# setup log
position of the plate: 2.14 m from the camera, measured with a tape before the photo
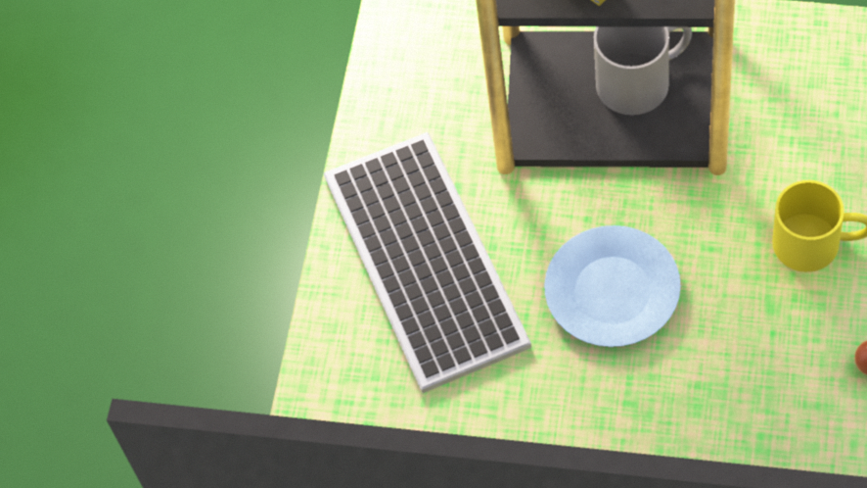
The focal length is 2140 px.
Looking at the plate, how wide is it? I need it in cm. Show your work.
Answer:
Distance = 214.0 cm (your figure)
Endpoints: (545, 285), (679, 285)
Size in pixels = 679 - 545 = 134 px
Real size = distance * size in pixels / focal length = 214.0 * 134 / 2140 = 13.4 cm
